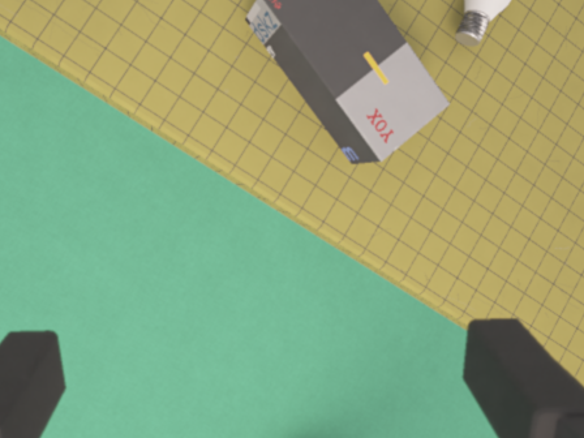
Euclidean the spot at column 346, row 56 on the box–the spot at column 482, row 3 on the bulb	3.1 in.
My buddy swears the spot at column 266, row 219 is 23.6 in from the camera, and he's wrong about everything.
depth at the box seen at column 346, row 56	8.1 in.
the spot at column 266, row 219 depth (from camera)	34 in.
